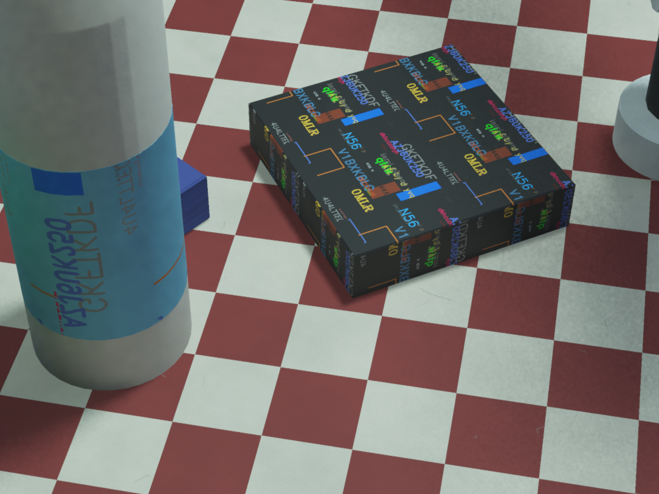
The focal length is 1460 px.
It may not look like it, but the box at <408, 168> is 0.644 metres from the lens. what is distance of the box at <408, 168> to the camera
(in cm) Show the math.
Distance from the camera ≈ 64.4 cm (given)
So the depth is 64.4 cm.
